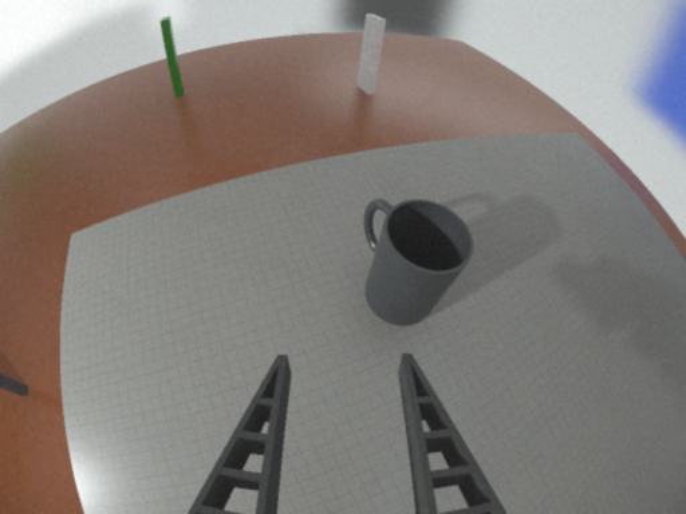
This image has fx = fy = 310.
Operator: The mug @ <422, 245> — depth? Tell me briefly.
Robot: 304 millimetres.
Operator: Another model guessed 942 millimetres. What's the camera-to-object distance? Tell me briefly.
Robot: Somewhere near 304 millimetres.
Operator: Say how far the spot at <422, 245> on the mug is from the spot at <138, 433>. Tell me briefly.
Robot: roughly 339 millimetres
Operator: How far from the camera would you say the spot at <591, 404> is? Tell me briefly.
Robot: Roughly 250 millimetres from the viewpoint.
